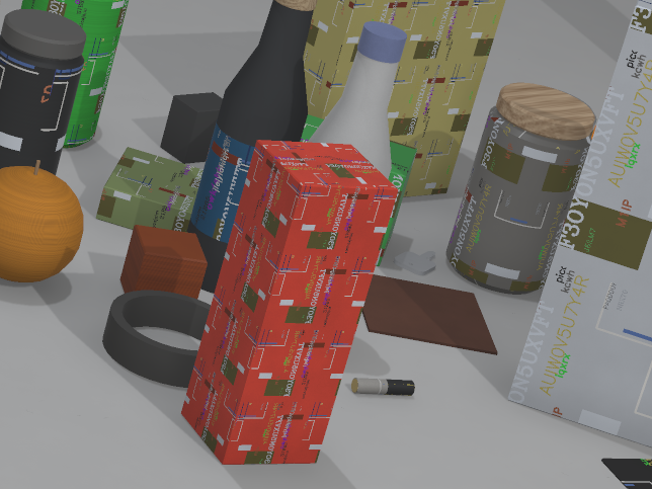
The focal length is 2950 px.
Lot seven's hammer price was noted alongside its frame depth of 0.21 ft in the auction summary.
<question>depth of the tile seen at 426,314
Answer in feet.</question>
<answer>7 ft.</answer>
